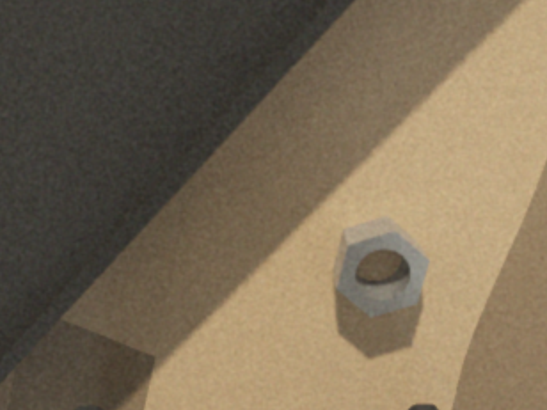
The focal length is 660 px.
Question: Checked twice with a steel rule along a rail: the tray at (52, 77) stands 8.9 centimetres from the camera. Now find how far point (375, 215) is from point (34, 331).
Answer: 5 centimetres

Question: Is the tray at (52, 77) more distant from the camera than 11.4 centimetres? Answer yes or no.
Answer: no

